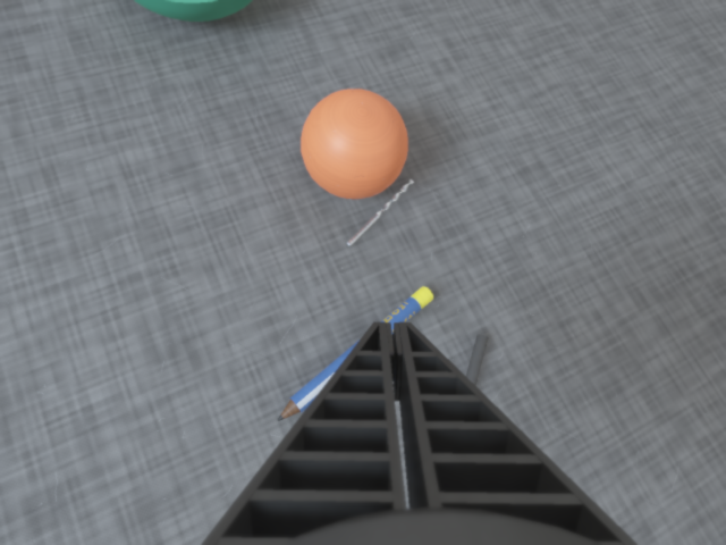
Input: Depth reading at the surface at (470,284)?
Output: 287 mm
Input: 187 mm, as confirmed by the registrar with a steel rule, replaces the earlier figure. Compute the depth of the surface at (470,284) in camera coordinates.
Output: 187 mm
